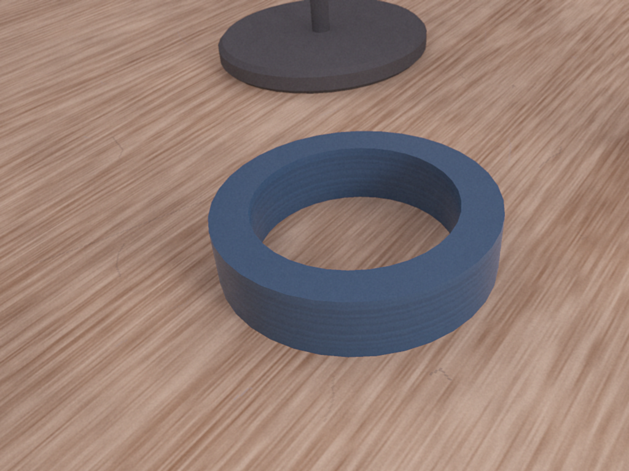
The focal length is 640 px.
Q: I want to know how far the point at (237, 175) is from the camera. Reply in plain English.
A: Depth: 251 millimeters.
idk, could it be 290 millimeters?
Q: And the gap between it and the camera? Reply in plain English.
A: 251 millimeters from the camera.
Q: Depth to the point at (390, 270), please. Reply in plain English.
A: The depth is 199 millimeters.
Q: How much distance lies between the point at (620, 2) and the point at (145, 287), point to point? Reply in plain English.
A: About 381 millimeters.
